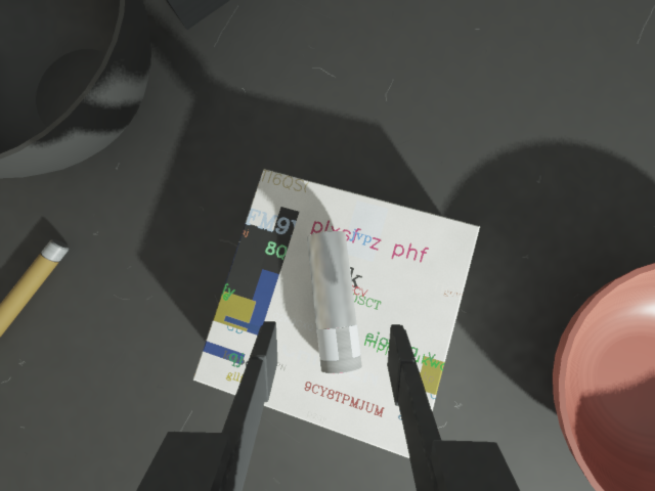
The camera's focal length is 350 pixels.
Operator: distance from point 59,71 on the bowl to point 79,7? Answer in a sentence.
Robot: In the real scene, point 59,71 on the bowl and point 79,7 are separated by 5.1 centimeters, point to point.
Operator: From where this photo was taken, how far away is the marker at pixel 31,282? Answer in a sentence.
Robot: Measured from the camera, the marker at pixel 31,282 is 25.1 centimeters away.
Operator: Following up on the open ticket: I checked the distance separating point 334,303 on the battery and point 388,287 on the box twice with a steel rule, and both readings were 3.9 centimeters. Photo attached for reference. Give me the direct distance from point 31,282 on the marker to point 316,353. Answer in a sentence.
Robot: Measured in 3D, the distance from point 31,282 on the marker to point 316,353 is 23.4 centimeters.
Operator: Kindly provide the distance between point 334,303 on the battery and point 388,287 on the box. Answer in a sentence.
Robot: The 3D distance between point 334,303 on the battery and point 388,287 on the box comes to 3.9 centimeters.
